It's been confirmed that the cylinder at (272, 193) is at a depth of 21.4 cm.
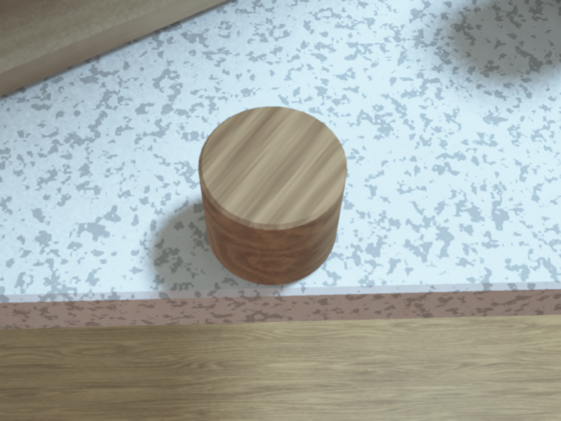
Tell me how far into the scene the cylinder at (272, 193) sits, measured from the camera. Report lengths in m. 0.214 m
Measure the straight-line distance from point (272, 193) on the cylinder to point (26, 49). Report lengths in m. Approximately 0.126 m
